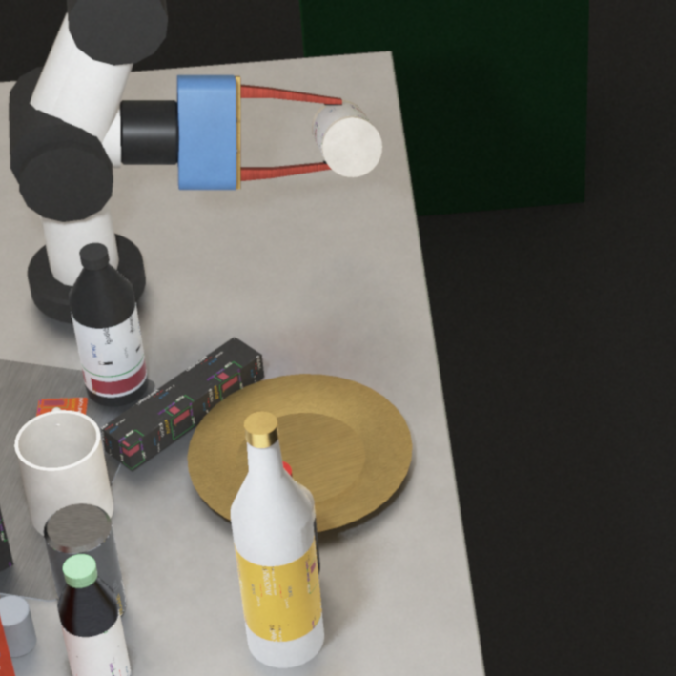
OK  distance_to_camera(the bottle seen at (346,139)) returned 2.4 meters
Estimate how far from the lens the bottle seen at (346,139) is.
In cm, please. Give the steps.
Distance from the camera ≈ 240.0 cm (as stated)
No estimate is needed, so the answer is 240.0 cm.
